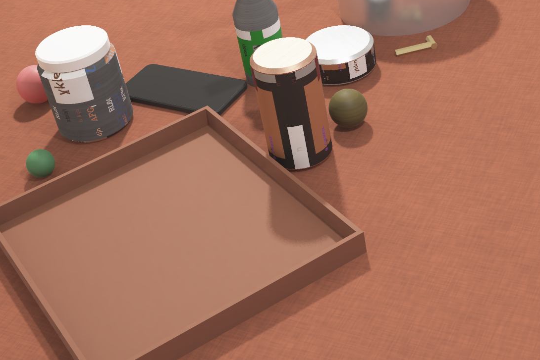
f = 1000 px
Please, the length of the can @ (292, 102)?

Approximately 13.4cm.

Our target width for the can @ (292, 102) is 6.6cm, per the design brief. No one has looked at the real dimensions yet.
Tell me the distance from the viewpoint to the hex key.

116cm, roughly.

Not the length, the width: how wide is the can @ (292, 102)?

Just about 6.4cm.

